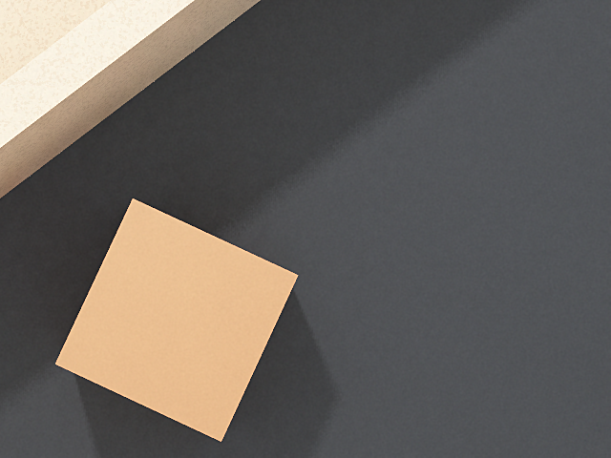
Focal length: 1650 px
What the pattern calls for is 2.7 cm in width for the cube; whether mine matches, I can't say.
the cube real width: 4.9 cm
